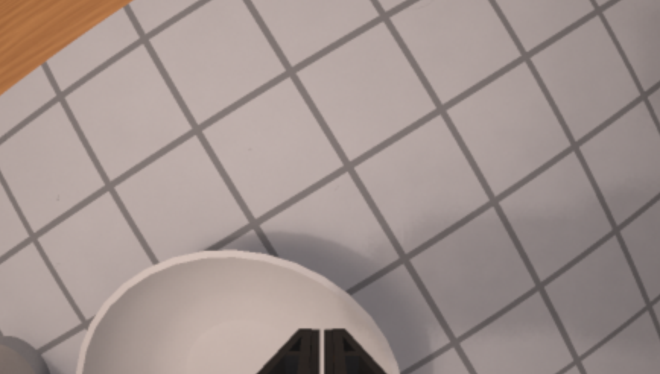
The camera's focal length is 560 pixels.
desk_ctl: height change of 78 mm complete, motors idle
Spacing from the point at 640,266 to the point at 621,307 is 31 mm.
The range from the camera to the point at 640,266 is 338 mm.
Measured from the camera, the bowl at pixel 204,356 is 326 mm away.
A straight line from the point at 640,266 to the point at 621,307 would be 31 mm long.
